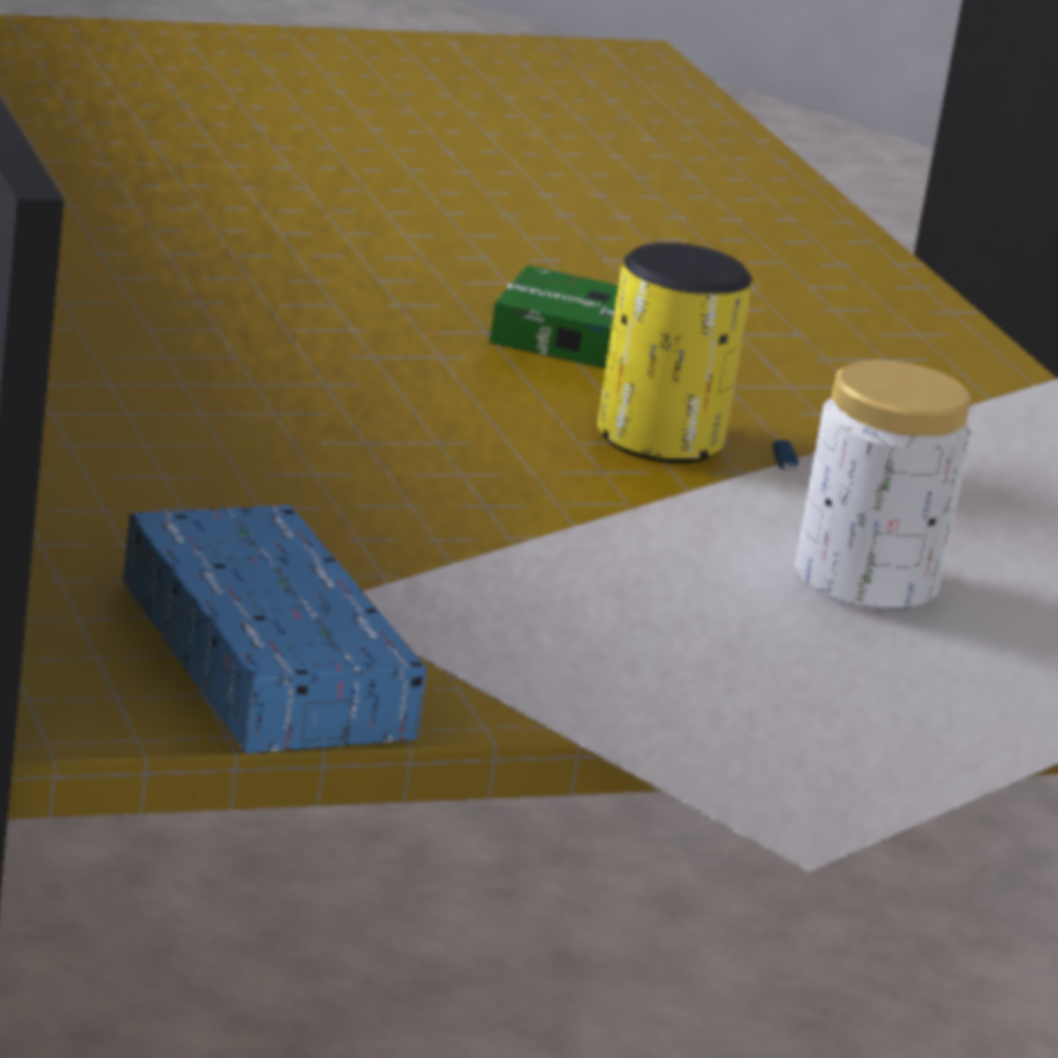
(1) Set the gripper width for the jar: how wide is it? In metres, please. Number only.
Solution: 0.08
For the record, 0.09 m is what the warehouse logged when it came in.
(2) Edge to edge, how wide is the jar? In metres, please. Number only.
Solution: 0.09
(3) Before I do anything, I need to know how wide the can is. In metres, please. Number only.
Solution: 0.09
